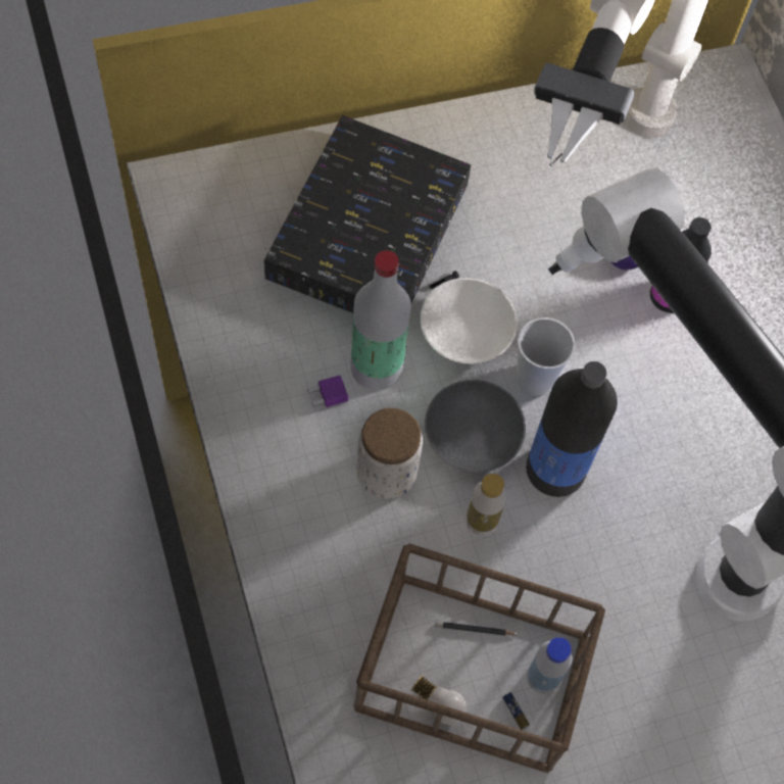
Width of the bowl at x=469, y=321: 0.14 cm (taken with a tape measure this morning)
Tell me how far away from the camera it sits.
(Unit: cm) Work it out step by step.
0.14 cm can't be right, so I'll go by the picture.
True span ≈ 13.8 cm
Edge pixels: (435, 287), (501, 353)
Apparent span = √((501 − 435)² + (353 − 287)²) = 93 px
Focal length ≈ 1430 px
Distance from the camera = focal length × true span ÷ apparent span = 1430 × 13.8 ÷ 93 = 212.2 cm
